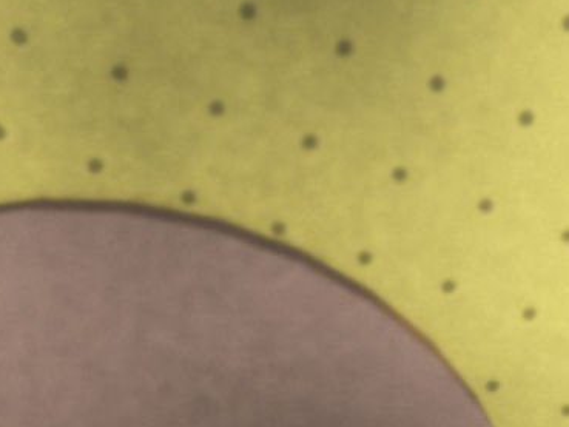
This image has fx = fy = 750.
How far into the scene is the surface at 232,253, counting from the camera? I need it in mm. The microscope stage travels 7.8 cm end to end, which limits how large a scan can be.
72 mm
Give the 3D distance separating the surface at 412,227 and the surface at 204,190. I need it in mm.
21 mm
